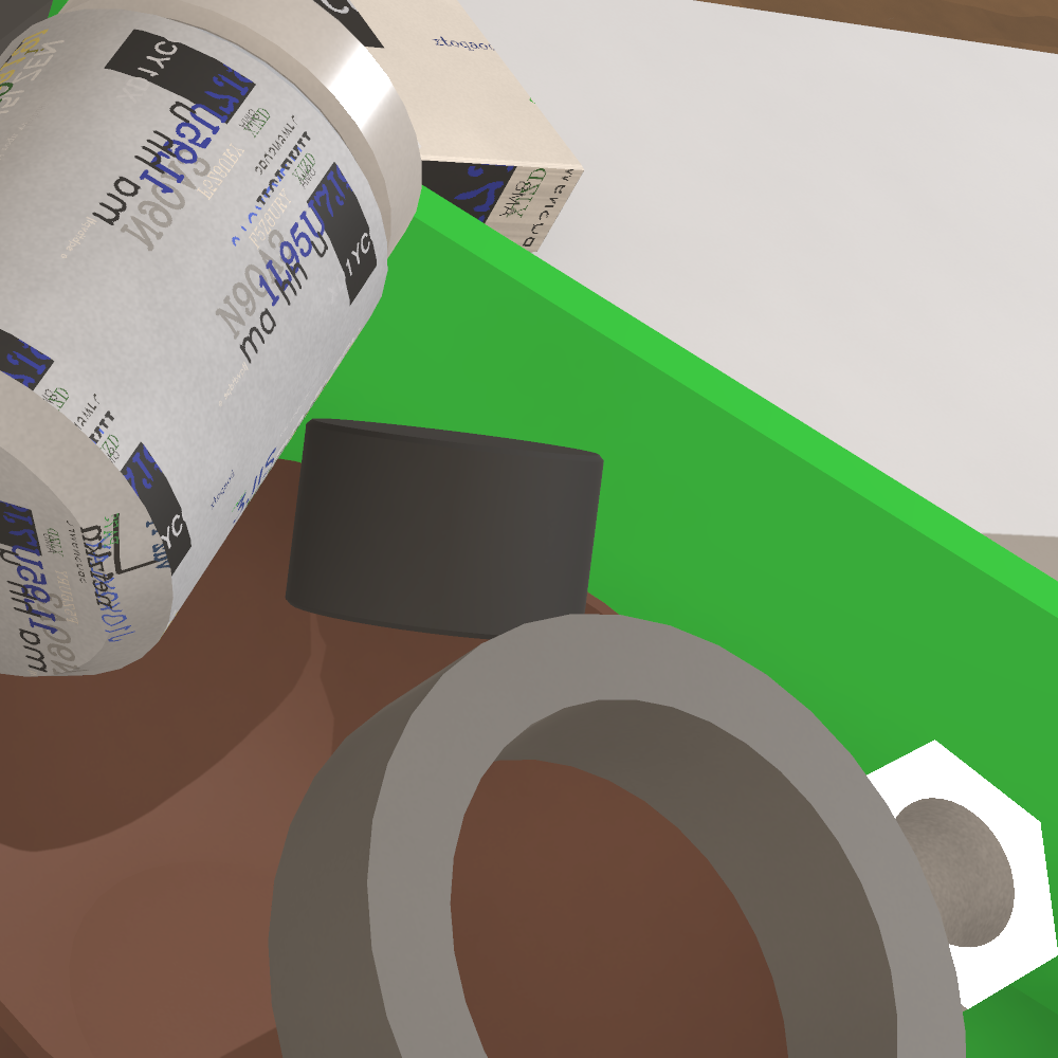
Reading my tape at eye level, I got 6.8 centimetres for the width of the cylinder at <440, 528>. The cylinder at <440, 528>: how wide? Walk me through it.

Actual size: about 6.8 cm (as stated)
There's nothing to calculate: the width is 6.8 cm.
